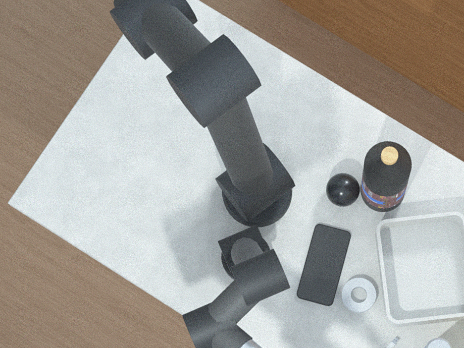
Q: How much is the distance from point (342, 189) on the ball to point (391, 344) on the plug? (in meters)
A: about 0.31 m
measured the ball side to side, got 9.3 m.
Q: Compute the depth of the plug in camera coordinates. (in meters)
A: about 2.99 m
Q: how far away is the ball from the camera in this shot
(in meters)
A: about 3 m
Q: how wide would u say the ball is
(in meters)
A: That 9.3 m doesn't fit this picture. I'd estimate 0.07 m.
